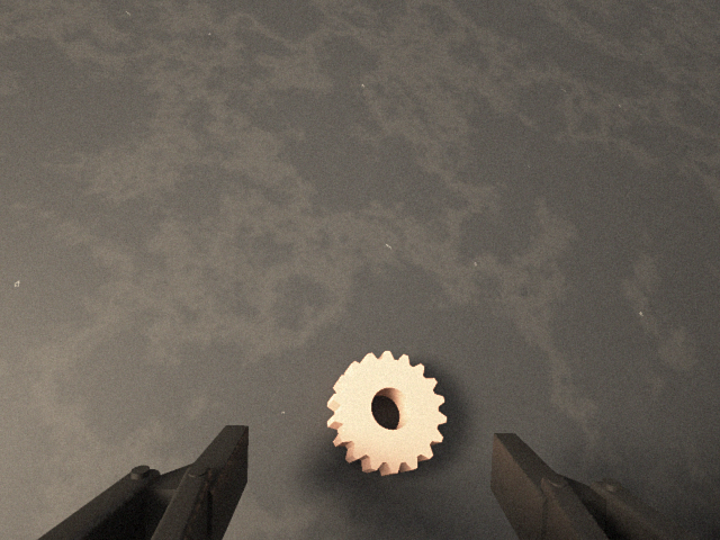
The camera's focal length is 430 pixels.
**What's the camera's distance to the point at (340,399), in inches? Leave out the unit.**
7.2

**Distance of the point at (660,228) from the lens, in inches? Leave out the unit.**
12

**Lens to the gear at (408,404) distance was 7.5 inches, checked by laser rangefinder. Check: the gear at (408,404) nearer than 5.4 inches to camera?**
no

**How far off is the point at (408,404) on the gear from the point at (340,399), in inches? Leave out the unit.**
1.2

